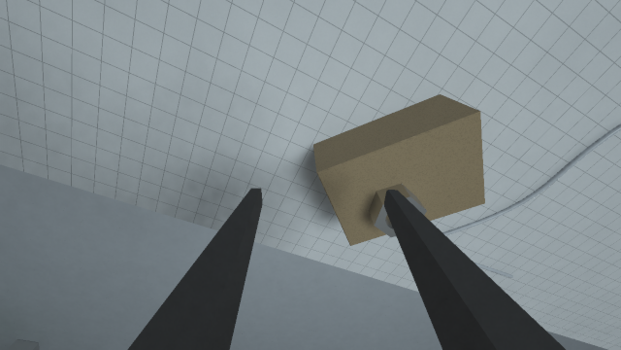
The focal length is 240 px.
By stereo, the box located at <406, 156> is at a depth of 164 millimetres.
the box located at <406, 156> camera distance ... 164 millimetres
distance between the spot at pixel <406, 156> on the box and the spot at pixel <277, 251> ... 1211 millimetres
